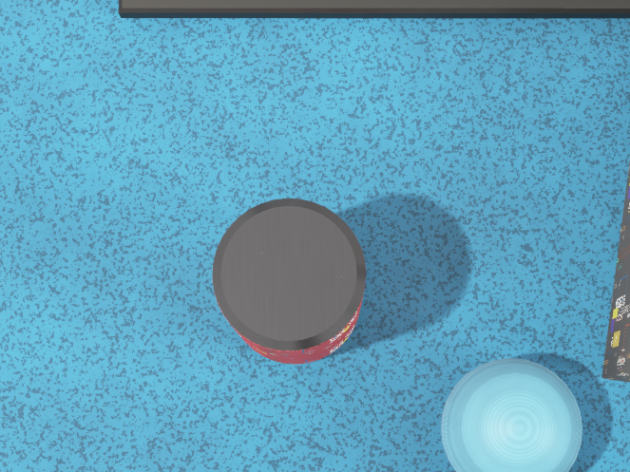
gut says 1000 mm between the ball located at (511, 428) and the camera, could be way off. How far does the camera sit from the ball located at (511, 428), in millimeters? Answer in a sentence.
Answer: The ball located at (511, 428) sits 722 mm from the camera.
